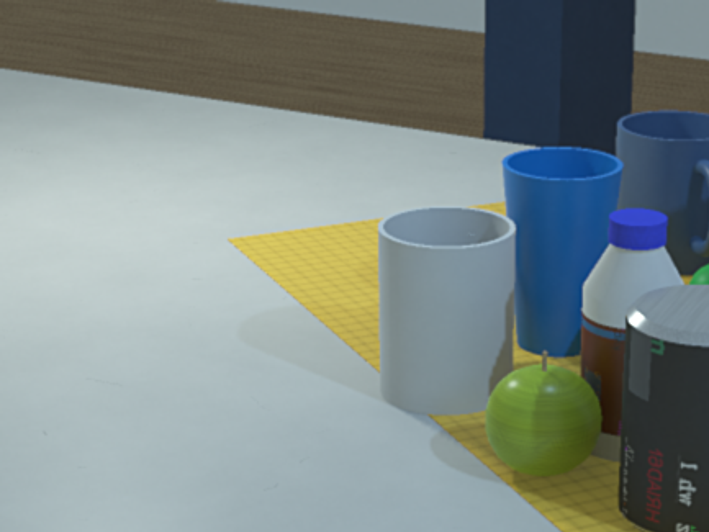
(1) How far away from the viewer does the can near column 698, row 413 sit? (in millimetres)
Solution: 834
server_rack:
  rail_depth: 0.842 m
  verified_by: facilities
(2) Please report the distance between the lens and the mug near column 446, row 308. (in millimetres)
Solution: 978
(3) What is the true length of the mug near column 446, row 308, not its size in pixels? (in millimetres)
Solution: 124
